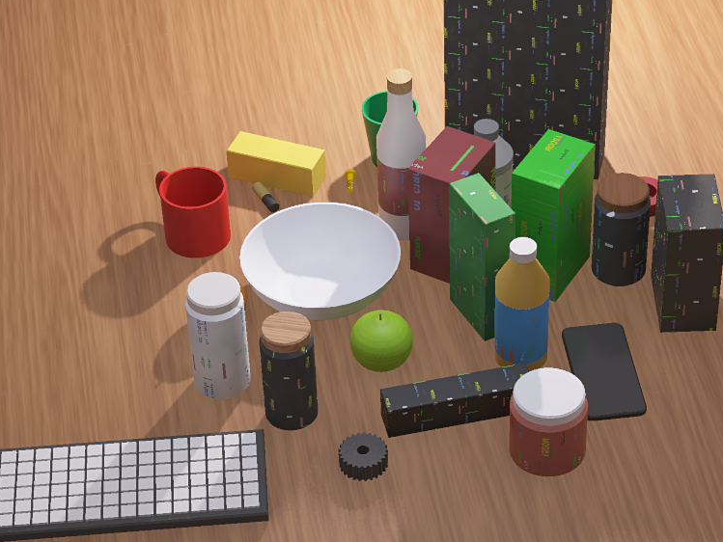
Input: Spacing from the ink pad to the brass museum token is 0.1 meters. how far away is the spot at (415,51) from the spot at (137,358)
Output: 0.69 meters.
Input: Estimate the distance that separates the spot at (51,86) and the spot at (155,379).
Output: 0.6 meters.
